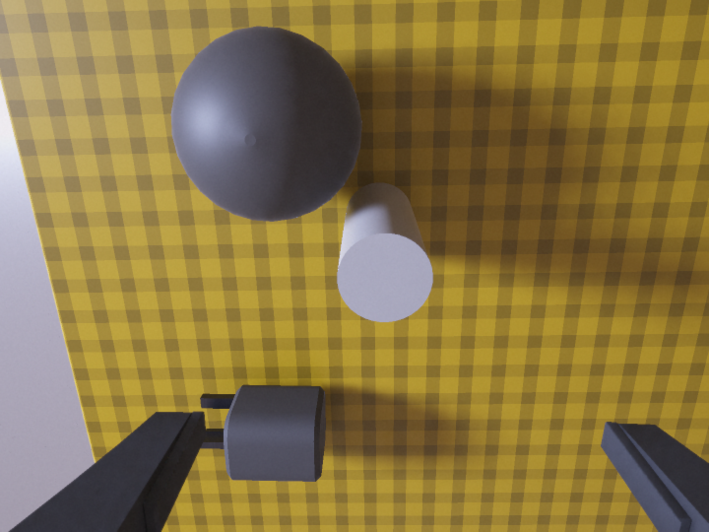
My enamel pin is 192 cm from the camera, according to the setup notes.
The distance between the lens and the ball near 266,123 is 16 cm.
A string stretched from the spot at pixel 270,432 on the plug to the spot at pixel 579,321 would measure 16 cm.
